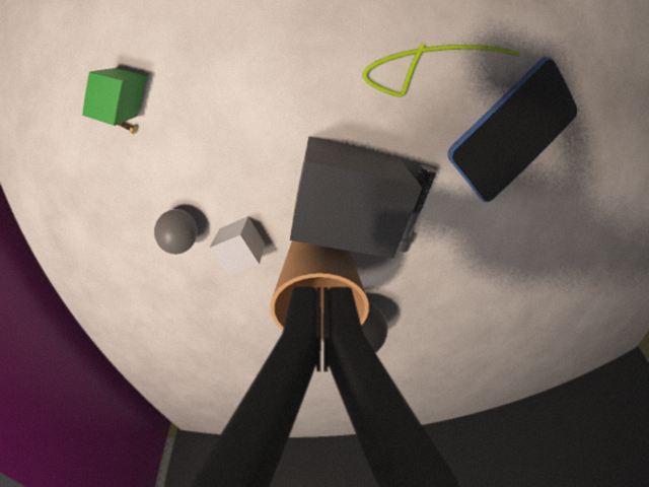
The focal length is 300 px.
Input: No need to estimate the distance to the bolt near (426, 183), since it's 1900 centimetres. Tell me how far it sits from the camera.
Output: 1900 centimetres can't be right. It looks like about 23.9 centimetres.
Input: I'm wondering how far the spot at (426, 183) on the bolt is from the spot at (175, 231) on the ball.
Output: Approx. 22 centimetres.
